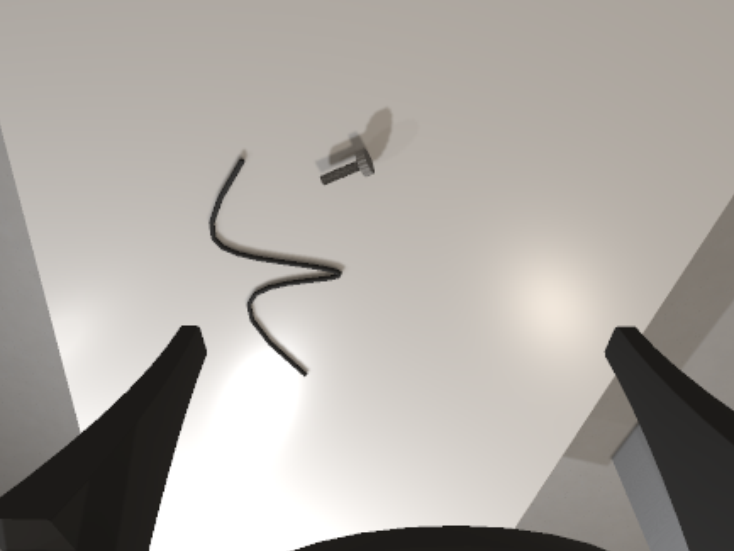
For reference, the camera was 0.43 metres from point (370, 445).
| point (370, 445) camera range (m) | 0.43 |
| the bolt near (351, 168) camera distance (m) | 0.28 |
